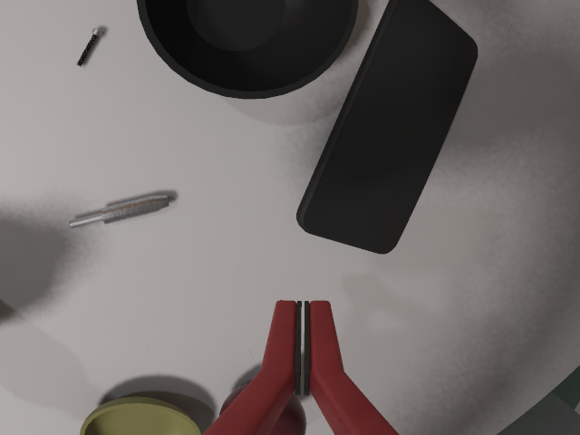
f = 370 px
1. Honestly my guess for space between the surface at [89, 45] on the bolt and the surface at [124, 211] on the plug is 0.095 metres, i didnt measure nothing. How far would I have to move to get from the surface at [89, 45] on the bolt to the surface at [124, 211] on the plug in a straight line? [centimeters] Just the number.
7.7
